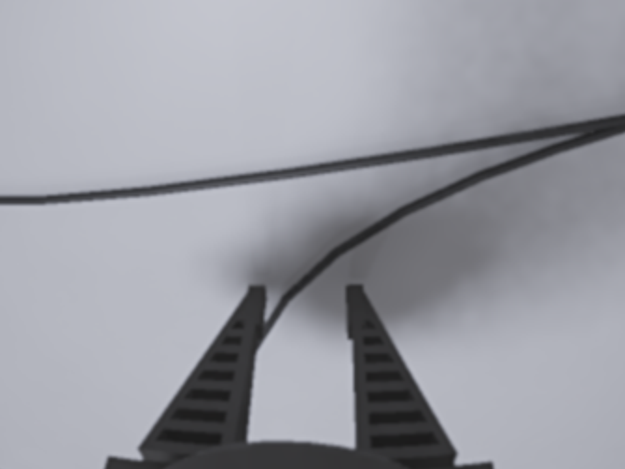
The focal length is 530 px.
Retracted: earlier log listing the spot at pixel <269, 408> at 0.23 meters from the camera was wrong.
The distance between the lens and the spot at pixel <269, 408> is 0.231 meters.
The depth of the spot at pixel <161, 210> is 0.163 meters.
